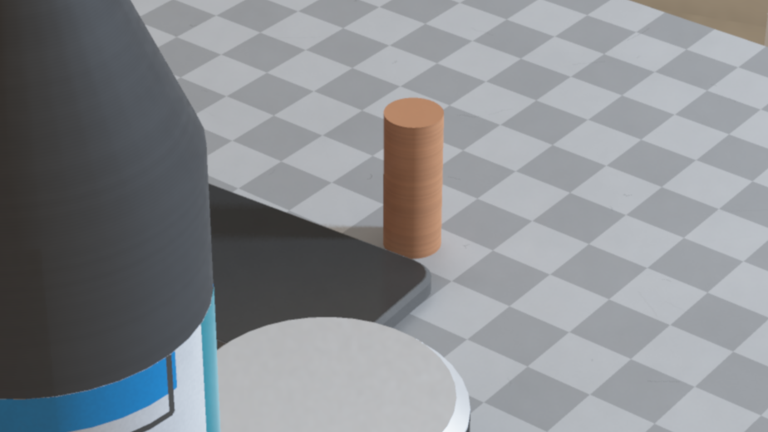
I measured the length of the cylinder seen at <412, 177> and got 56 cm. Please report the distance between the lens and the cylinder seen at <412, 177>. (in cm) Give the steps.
56 cm can't be right, so I'll go by the picture.
Real size ≈ 5.6 cm
Opposite edges: (413, 98), (413, 258)
Size in the image = 258 − 98 = 160 px
Focal length ≈ 2190 px
Distance from the camera = focal length × real size / size in the image = 2190 × 5.6 / 160 = 76.7 cm
